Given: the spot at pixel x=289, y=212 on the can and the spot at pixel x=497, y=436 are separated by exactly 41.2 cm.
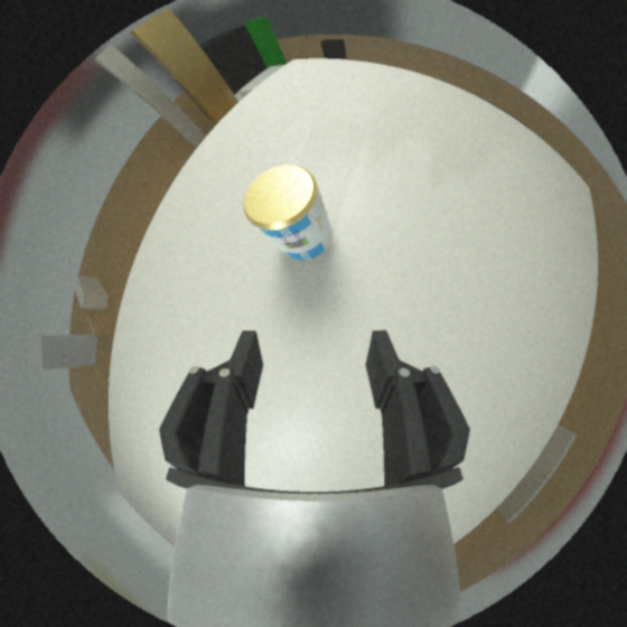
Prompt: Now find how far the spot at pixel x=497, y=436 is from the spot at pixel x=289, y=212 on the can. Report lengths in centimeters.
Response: 41.2 cm

